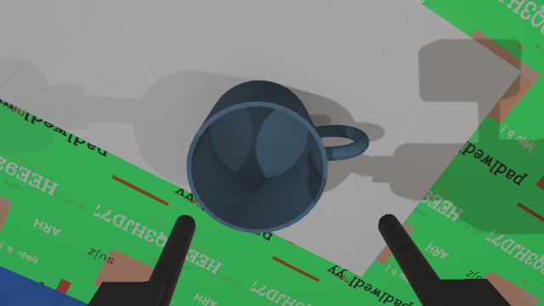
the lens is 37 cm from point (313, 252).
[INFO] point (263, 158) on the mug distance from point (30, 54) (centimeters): 21
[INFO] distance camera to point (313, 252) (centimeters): 37
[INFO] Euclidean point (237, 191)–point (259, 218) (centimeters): 4
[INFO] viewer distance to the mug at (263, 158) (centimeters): 33
